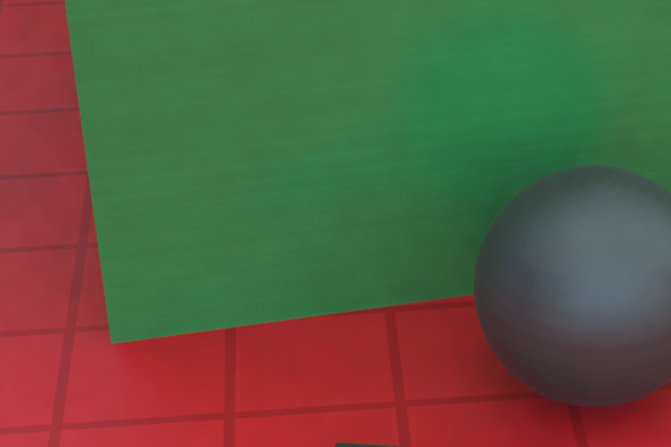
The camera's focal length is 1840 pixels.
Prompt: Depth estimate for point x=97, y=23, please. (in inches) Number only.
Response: 19.6

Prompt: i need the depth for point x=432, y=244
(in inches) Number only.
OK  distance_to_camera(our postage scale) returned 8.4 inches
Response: 21.8

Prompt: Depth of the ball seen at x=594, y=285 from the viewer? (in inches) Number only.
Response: 18.6

